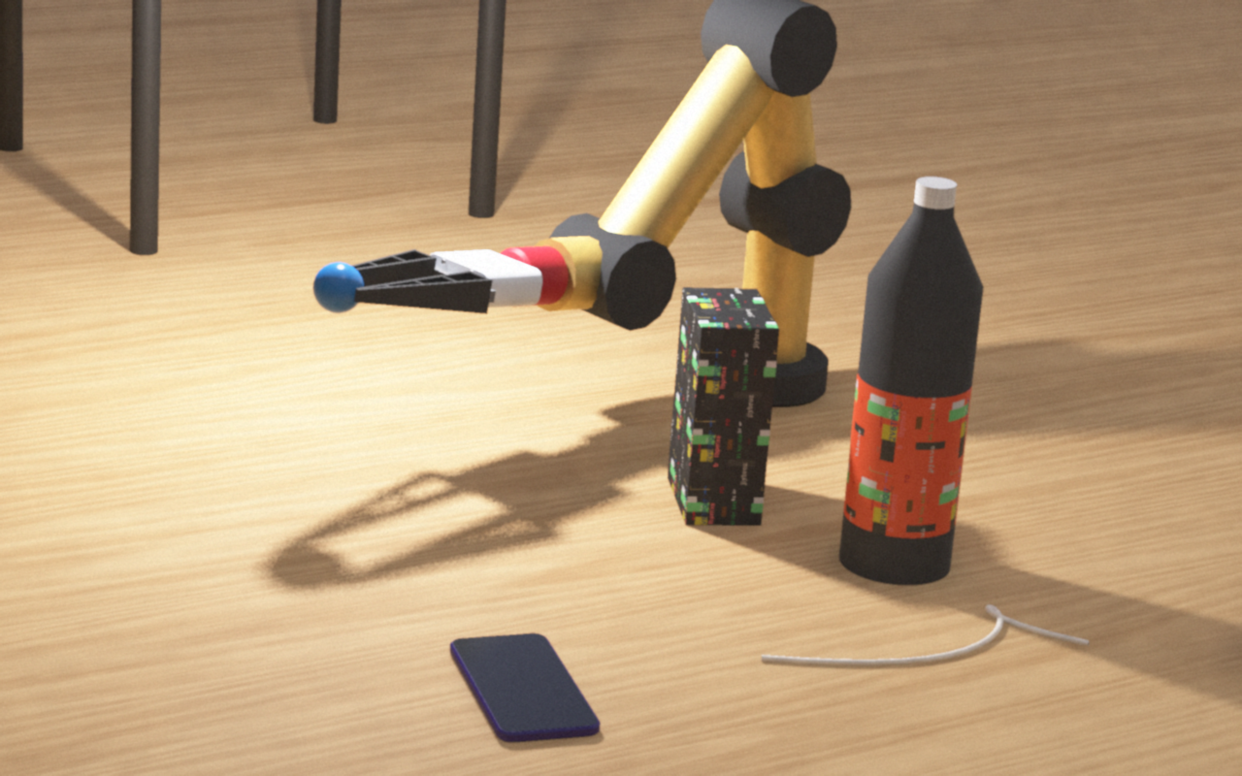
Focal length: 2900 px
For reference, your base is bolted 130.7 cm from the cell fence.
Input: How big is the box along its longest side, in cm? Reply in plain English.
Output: Roughly 19 cm.
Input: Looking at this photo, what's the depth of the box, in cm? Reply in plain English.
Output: Somewhere near 229 cm.
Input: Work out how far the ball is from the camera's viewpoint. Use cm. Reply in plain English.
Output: Its depth is about 224 cm.
